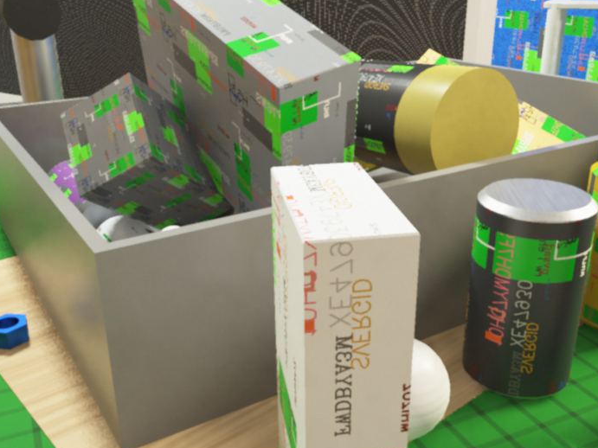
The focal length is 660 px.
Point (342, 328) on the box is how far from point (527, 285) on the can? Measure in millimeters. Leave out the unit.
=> 176
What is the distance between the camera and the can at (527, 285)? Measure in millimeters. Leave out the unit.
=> 365
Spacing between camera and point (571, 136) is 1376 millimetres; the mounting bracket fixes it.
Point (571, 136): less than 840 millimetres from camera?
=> No.
